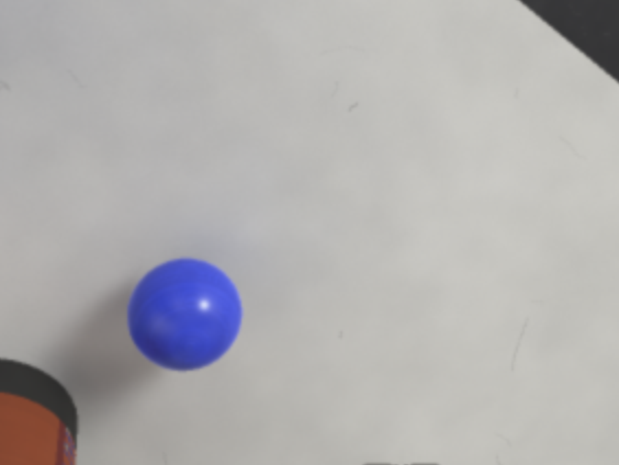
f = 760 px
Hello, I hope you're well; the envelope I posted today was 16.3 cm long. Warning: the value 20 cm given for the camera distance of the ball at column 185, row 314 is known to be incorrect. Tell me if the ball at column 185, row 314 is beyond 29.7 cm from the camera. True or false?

false

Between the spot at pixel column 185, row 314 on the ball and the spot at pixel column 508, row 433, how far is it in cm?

15 cm

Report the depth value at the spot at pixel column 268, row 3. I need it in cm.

19.1 cm

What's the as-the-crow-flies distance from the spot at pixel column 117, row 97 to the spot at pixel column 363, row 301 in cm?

9.8 cm

